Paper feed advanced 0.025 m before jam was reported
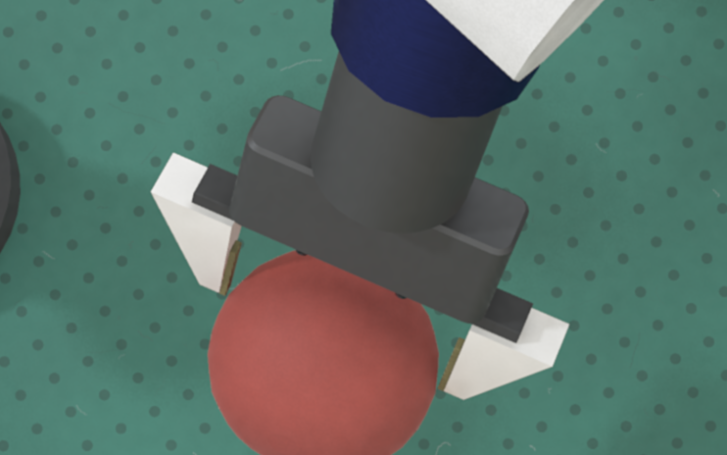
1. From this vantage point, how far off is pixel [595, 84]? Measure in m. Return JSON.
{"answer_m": 0.964}
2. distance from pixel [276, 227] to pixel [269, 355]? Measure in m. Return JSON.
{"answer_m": 0.048}
